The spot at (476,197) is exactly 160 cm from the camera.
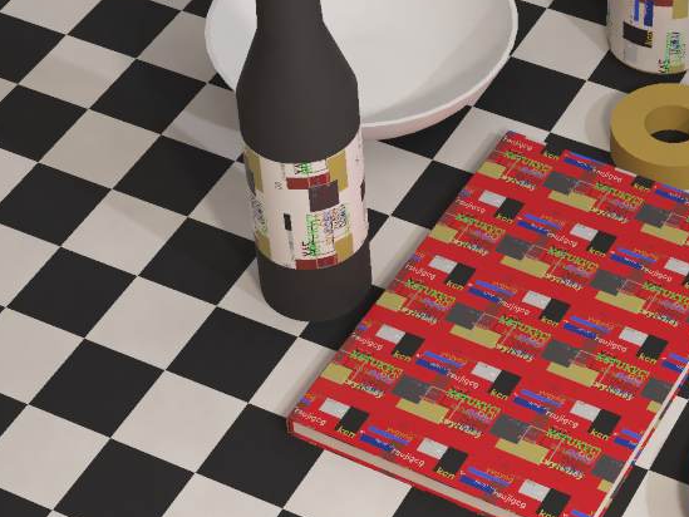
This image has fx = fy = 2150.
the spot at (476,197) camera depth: 160 cm
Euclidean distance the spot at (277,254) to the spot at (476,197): 17.7 cm
